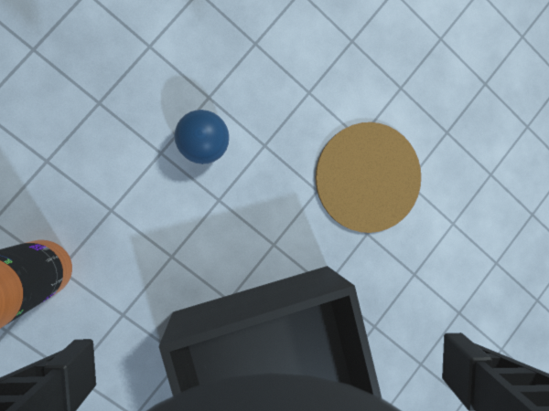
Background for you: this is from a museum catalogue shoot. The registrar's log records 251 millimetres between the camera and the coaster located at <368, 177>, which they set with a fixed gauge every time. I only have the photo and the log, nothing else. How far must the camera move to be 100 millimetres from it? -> 151 millimetres
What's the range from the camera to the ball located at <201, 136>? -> 200 millimetres
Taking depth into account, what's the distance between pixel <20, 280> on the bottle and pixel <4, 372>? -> 102 millimetres
